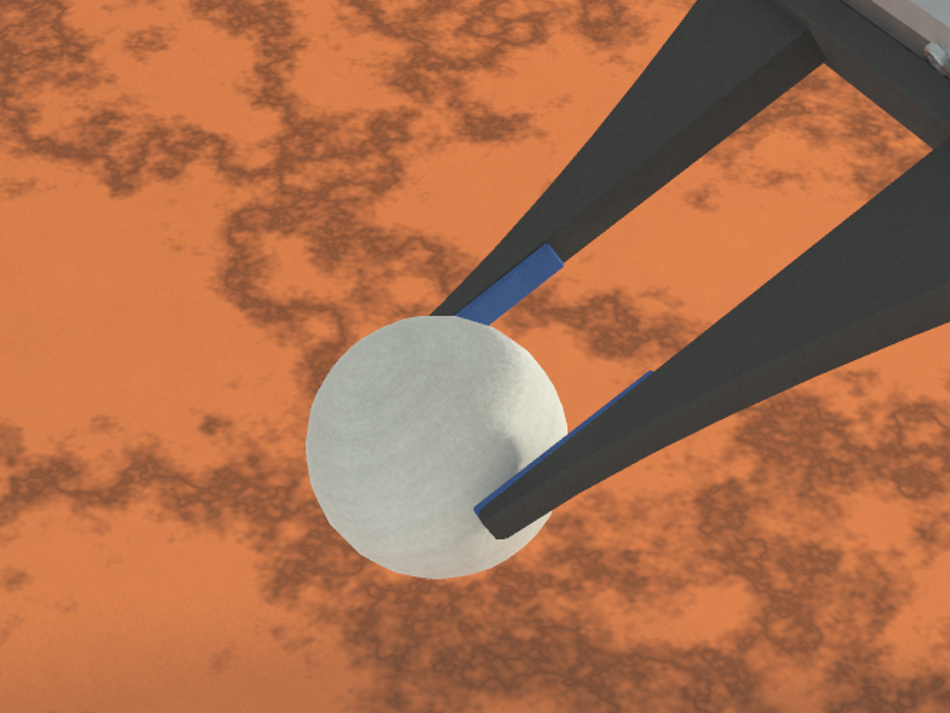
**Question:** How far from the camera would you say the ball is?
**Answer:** ~30.6 cm

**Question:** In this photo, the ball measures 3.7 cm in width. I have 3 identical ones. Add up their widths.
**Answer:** 11.1 cm

